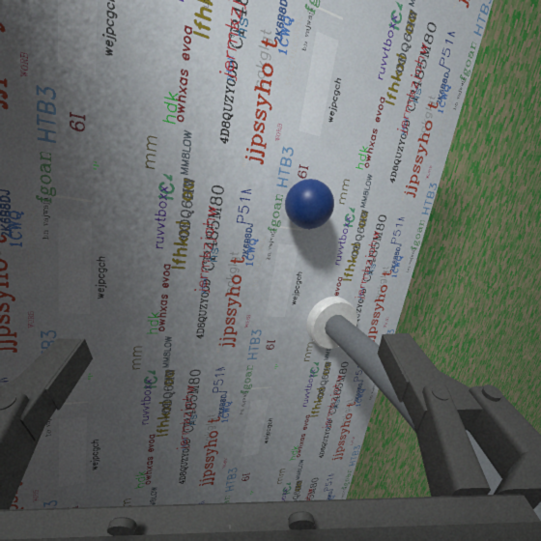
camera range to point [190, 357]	445 mm.
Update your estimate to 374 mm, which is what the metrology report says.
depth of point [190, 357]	374 mm.
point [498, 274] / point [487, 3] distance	1499 mm.
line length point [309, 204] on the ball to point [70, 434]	384 mm.
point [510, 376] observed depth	1841 mm.
